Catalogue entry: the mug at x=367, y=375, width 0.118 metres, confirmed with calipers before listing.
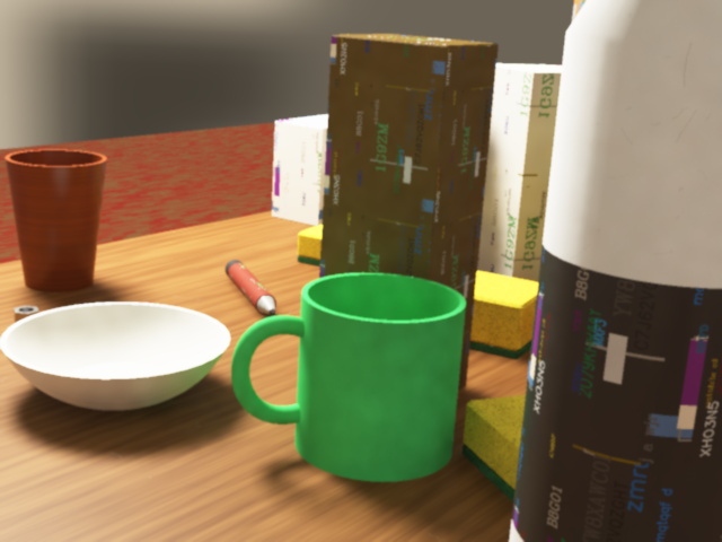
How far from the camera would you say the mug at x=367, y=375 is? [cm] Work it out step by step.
Actual span ≈ 11.8 cm (from the question)
Opposite edges: (231, 363), (457, 384)
Span in pixels = sqrt((457 - 231)^2 + (384 - 363)^2) = 227 px
Focal length ≈ 1020 px
Depth = focal length * actual span / span in pixels = 1020 * 11.8 / 227 = 53.0 cm
